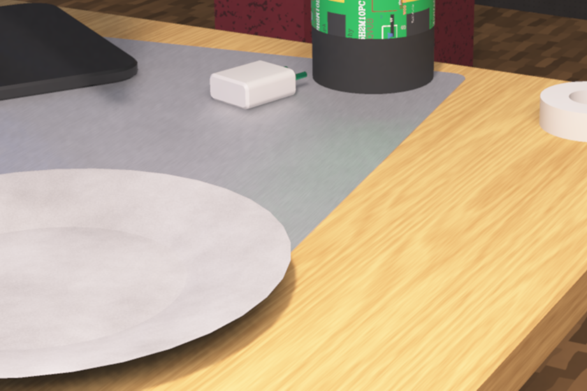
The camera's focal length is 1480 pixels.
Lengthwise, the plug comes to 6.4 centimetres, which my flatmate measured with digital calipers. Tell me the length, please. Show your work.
Physical span = 6.4 cm (as stated)
No estimate is needed, so the answer is 6.4 cm.
